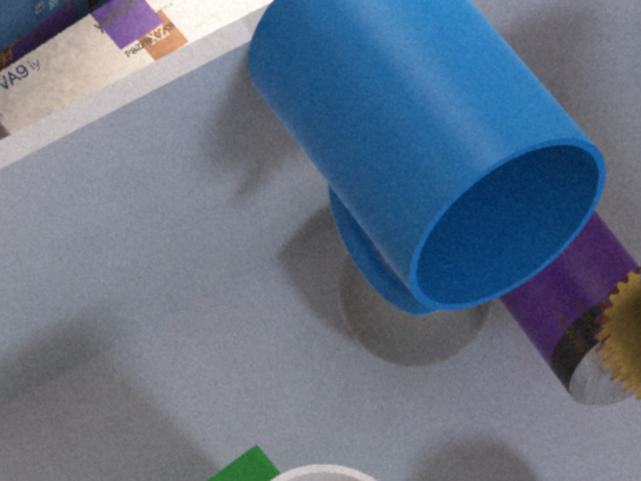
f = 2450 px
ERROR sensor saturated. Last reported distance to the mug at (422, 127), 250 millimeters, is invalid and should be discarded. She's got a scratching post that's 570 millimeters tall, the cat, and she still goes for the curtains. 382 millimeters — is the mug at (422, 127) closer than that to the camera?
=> No
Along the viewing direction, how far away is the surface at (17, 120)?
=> 1068 millimeters
